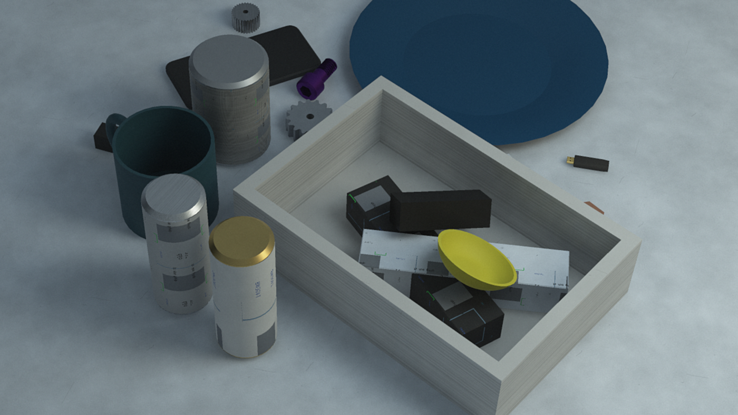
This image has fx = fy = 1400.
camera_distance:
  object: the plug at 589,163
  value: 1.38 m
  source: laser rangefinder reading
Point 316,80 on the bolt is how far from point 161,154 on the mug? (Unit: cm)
18.4
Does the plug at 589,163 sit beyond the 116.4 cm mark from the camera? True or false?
True.
